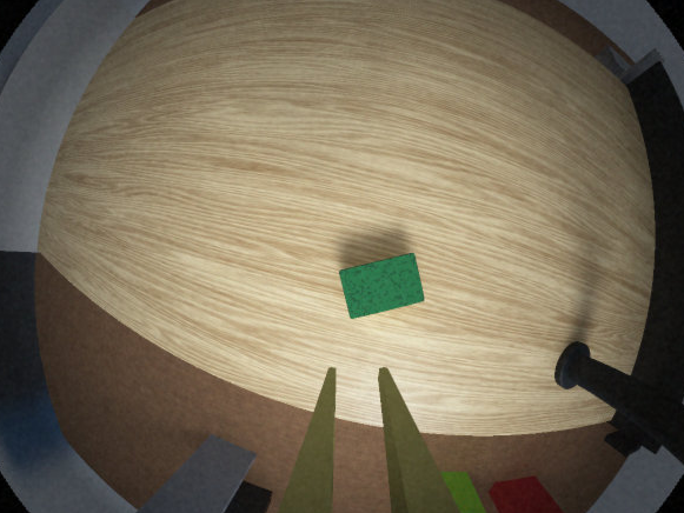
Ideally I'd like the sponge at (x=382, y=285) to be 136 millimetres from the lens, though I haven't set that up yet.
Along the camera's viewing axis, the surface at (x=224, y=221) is 348 millimetres out.
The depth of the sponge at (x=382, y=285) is 289 millimetres.
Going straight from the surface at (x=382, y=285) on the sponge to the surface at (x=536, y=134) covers 393 millimetres.
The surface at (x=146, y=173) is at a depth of 367 millimetres.
